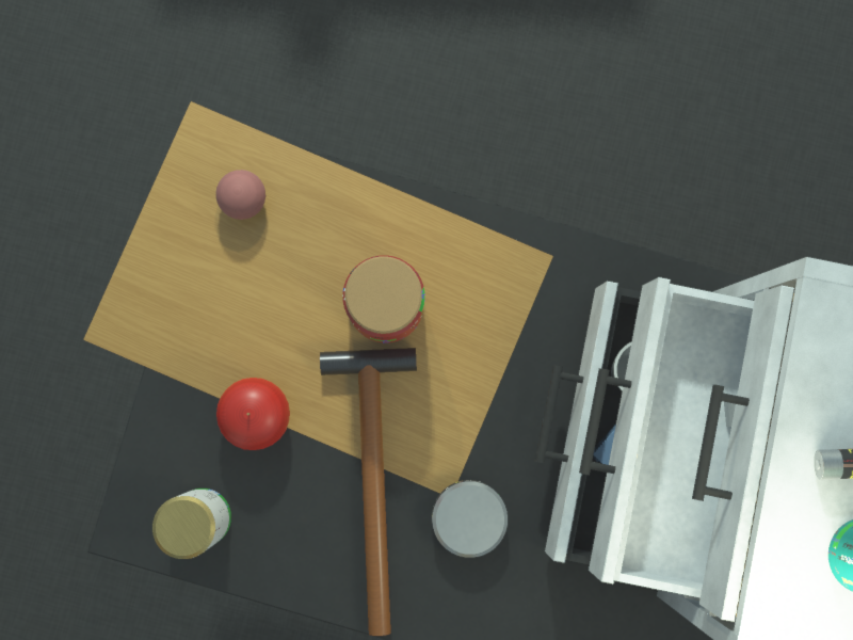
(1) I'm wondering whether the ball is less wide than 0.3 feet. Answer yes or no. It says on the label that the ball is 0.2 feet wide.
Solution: yes
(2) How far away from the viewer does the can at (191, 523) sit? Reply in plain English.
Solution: The camera sees the can at (191, 523) at a depth of 4.6 feet.
